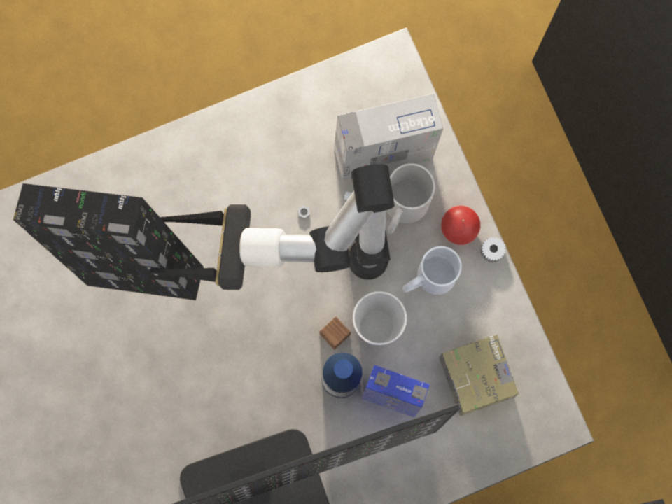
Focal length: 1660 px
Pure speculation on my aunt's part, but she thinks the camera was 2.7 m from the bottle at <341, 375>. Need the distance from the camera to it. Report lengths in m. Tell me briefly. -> About 2.6 m from the camera.
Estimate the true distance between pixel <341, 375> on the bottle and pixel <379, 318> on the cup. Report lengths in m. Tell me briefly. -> It comes to 0.2 m.
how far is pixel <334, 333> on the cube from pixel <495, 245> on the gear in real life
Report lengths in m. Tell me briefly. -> Around 0.3 m.
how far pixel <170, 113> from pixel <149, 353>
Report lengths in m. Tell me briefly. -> Close to 0.9 m.
